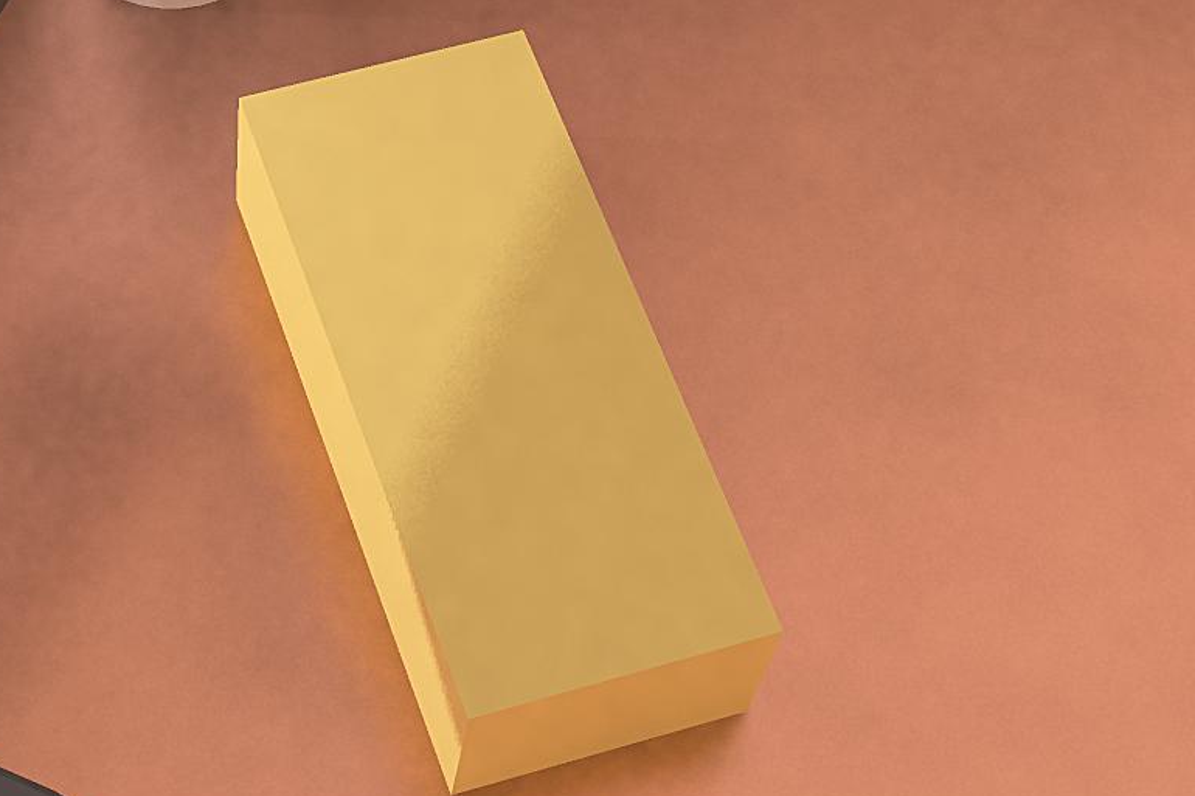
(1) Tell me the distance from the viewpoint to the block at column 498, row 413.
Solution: approximately 51.4 cm
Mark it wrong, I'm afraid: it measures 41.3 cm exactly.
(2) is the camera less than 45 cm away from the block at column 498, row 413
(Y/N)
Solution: Y
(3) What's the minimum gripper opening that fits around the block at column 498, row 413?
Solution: approximately 5.3 cm
